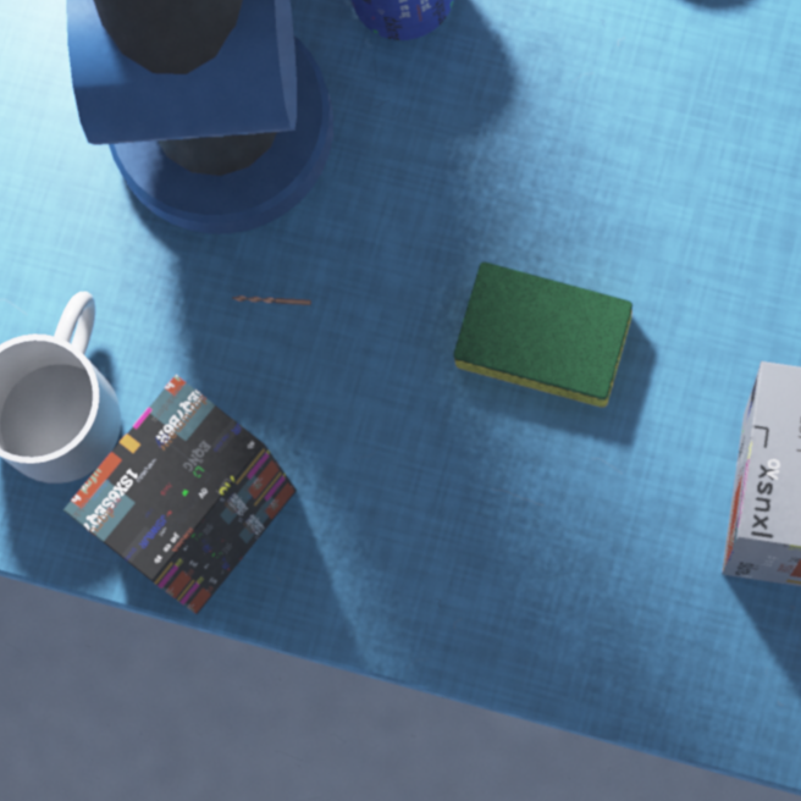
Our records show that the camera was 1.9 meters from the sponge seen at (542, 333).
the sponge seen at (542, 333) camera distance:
1.9 meters
